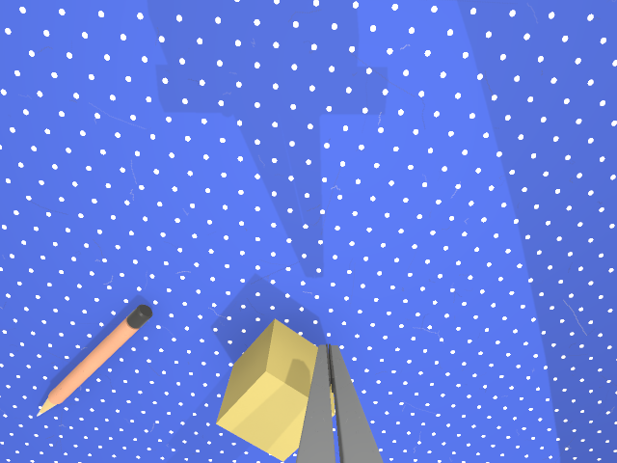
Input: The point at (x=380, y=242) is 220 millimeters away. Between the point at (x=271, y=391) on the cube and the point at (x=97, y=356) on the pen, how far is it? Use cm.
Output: 13.2
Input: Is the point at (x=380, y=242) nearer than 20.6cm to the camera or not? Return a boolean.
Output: false
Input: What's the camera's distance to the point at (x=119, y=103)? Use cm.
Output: 19.3
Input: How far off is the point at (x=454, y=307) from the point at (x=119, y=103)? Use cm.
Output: 24.5
